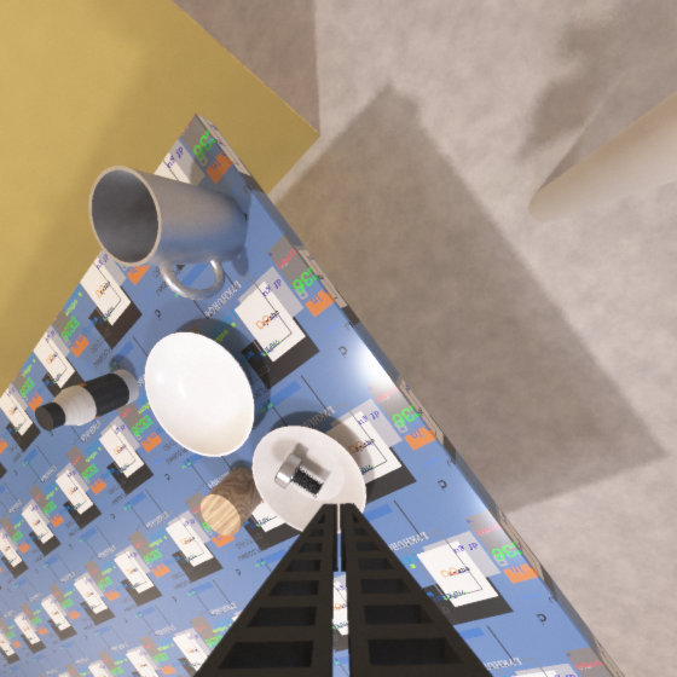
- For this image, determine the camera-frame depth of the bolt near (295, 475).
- 368 mm
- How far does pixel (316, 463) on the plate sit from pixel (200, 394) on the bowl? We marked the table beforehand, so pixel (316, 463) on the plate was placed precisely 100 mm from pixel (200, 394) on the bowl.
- 100 mm
